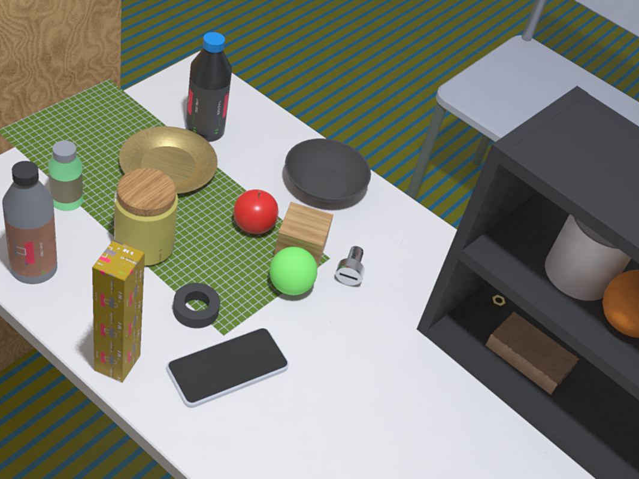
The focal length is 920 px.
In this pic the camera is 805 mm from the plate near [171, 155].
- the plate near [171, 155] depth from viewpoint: 805 mm
